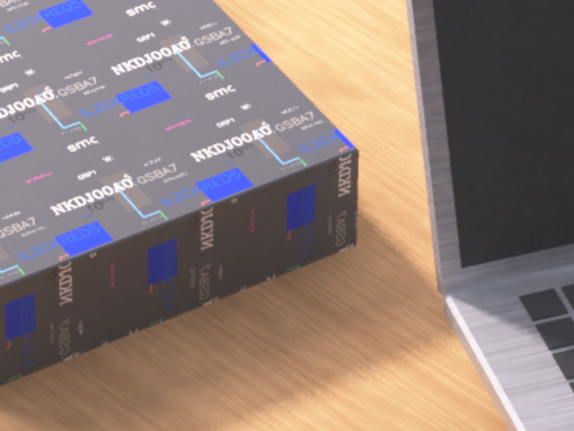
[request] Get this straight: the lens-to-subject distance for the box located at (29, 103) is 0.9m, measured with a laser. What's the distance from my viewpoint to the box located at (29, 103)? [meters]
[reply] 0.9m
